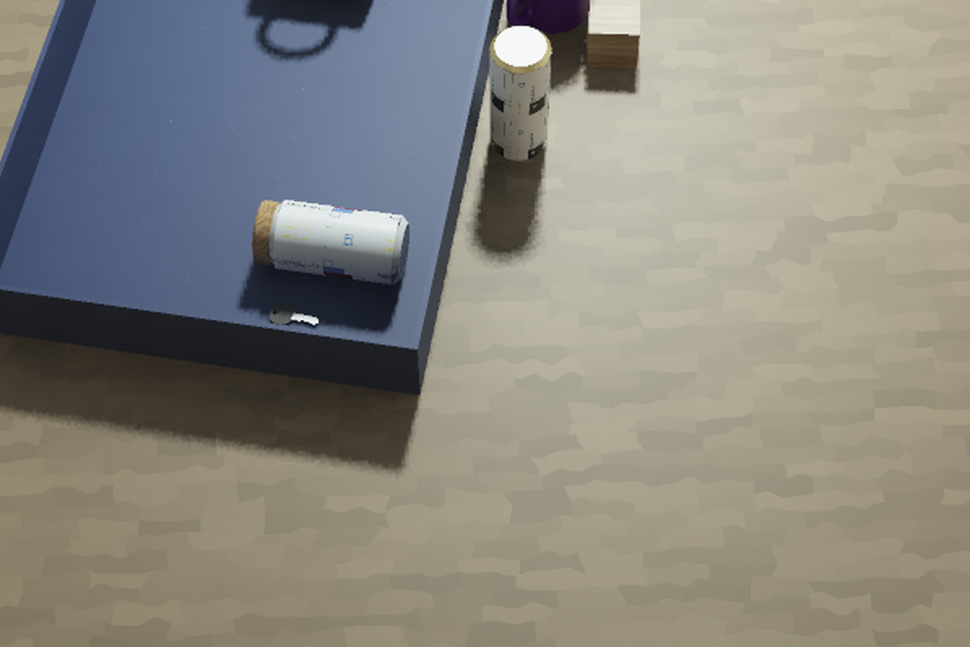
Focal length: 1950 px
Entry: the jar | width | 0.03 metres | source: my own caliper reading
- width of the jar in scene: 0.03 metres
